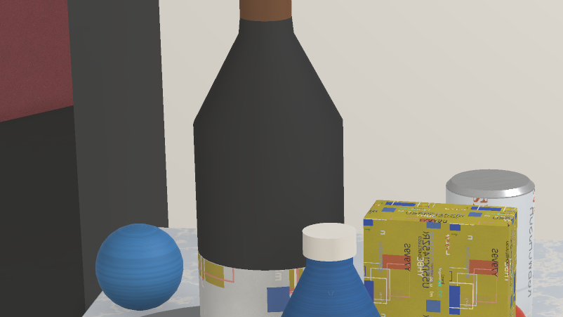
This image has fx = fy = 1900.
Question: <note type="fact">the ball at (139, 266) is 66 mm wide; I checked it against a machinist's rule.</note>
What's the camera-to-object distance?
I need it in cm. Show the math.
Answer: True span ≈ 6.6 cm, as given
Edge pixels: (95, 267), (182, 267)
Span in the image = 182 − 95 = 87 px
Distance from the camera = focal length × true span ÷ span in the image = 1900 × 6.6 ÷ 87 = 144.1 cm
